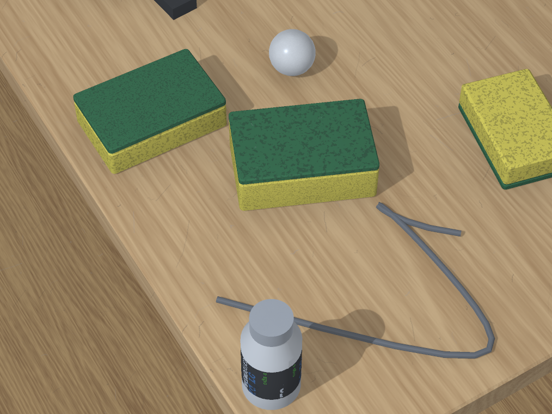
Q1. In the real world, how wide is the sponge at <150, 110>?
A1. Approximately 7.5 cm.

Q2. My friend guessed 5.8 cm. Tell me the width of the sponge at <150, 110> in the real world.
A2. Approximately 7.5 cm.

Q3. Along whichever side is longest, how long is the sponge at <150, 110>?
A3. Approximately 11.1 cm.

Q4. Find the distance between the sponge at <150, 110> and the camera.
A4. Approximately 109.2 cm.

